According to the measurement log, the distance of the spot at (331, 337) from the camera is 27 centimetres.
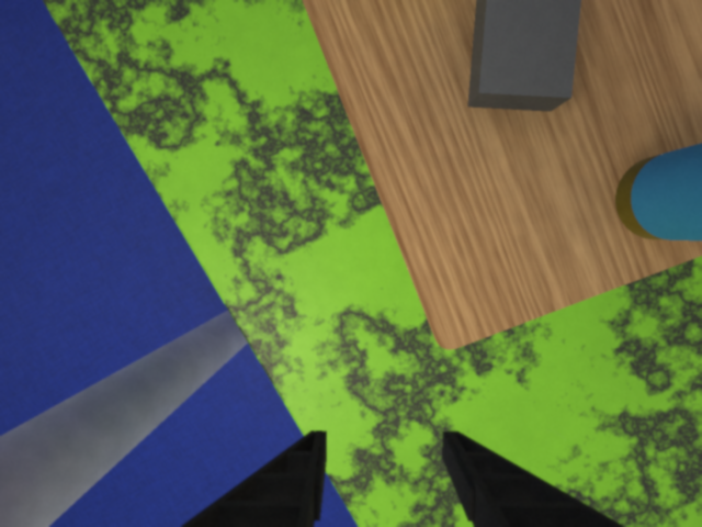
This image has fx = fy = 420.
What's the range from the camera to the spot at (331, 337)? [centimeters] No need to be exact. 27 centimetres
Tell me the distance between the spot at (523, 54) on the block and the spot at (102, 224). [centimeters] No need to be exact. 112 centimetres
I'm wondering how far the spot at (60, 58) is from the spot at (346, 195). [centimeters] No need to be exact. 116 centimetres
